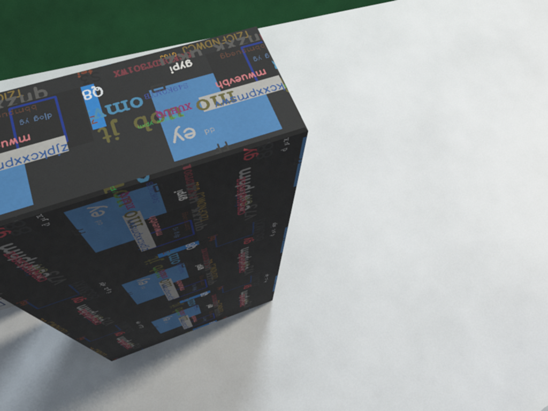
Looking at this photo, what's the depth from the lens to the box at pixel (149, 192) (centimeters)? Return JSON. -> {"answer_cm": 11.7}
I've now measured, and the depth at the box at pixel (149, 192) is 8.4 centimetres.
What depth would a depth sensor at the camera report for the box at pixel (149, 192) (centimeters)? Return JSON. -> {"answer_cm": 8.4}
